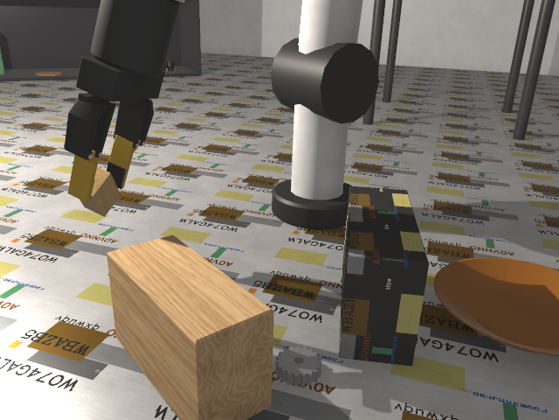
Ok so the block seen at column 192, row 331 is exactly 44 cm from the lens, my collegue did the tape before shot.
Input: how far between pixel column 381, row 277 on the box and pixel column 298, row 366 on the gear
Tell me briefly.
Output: 13.7 cm
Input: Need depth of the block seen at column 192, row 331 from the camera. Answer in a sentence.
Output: That's 44 cm.
